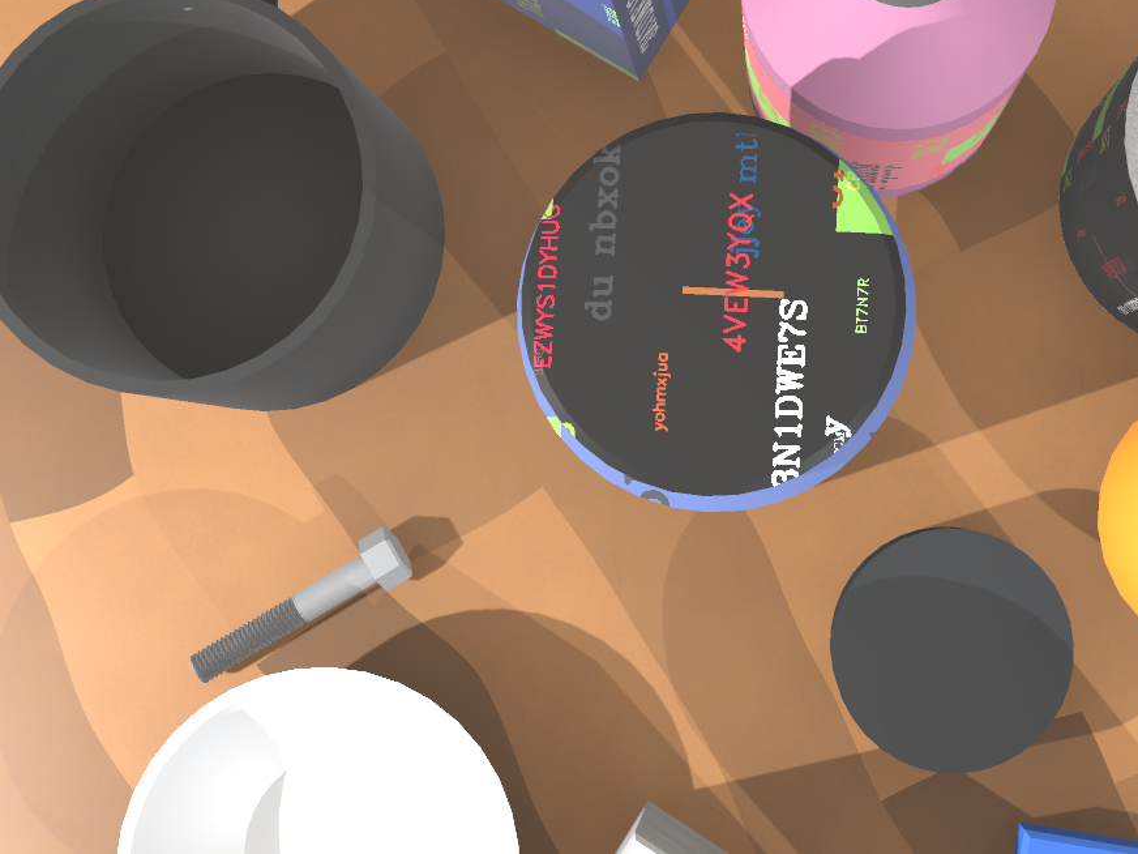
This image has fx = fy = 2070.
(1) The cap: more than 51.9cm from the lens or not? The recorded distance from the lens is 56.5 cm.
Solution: Yes.
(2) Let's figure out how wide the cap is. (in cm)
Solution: 6.6cm
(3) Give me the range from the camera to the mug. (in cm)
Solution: The camera is 59.9cm from the mug.
